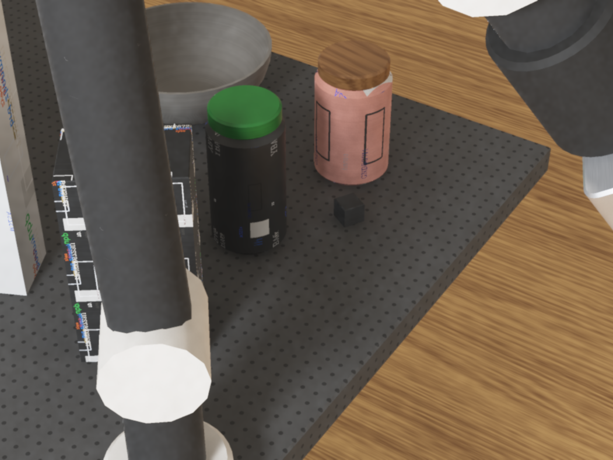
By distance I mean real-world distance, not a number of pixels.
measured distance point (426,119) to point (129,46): 25.1 inches.
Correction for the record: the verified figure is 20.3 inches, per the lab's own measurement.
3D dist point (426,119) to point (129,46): 20.3 inches.
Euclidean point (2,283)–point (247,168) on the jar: 7.1 inches.
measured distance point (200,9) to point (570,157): 51.7 inches.
